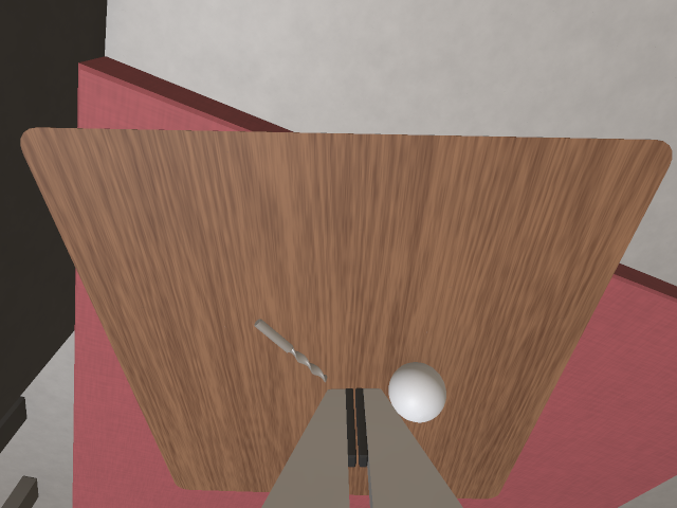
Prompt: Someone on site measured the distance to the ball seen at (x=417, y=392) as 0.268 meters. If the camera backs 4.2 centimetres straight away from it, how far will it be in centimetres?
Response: That would be 31 centimetres.

